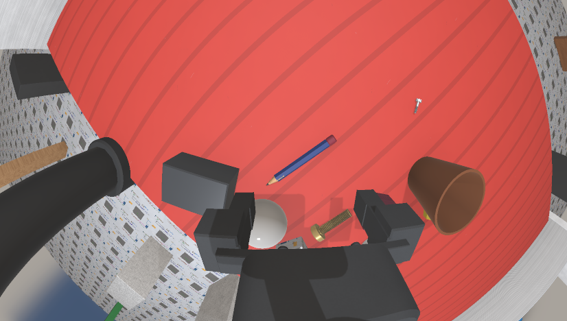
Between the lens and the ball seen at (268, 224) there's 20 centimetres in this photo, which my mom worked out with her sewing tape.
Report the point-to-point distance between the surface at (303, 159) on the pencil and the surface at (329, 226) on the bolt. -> Around 8.6 centimetres
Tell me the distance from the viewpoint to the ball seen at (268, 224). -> 20 centimetres
